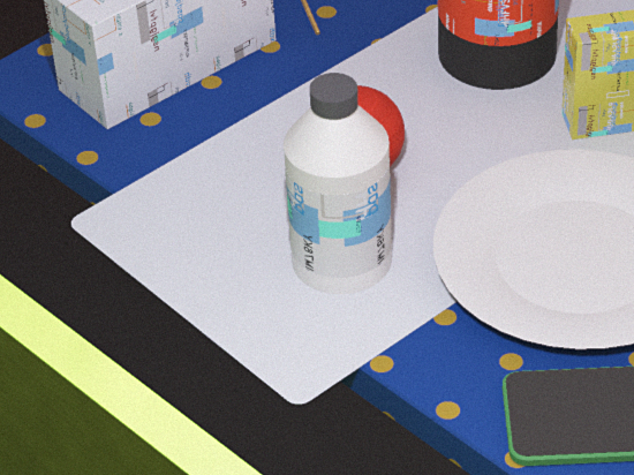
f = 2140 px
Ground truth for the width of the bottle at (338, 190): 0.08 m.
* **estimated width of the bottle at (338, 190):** 0.08 m
